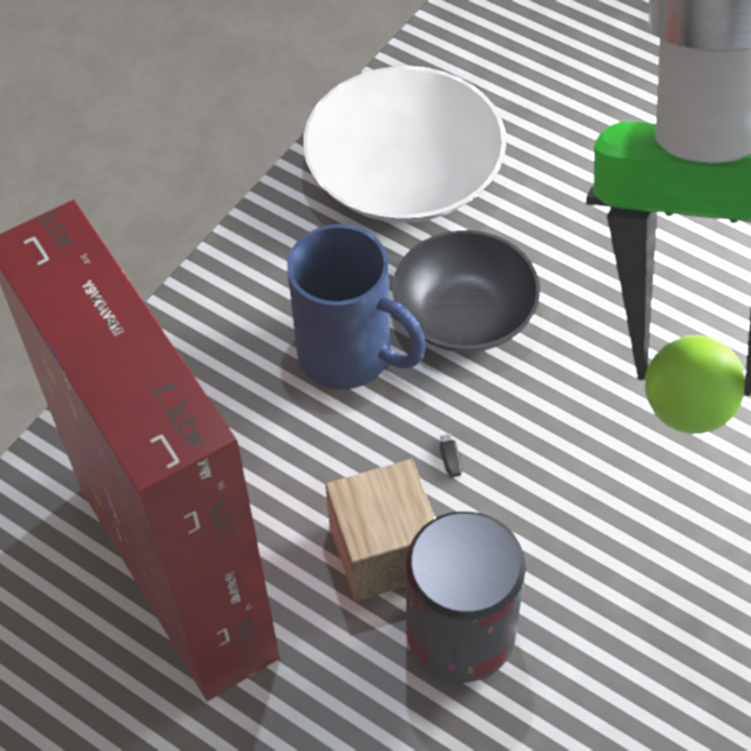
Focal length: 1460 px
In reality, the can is 2.8 inches wide.
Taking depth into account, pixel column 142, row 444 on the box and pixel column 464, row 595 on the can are 9.6 inches apart.
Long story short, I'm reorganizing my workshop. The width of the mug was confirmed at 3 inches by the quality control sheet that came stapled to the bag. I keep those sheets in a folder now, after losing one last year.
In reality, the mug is 3 inches wide.
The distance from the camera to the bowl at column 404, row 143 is 48.7 inches.
